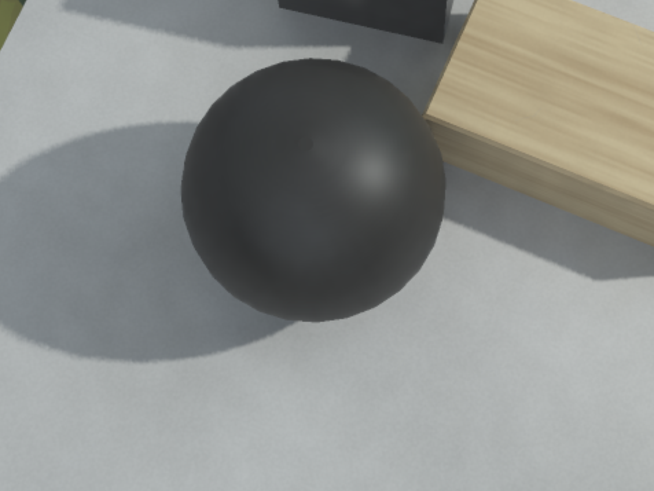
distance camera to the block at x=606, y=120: 26.5 cm
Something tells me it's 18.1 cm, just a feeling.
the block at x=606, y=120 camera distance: 26.5 cm
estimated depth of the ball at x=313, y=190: 23.3 cm
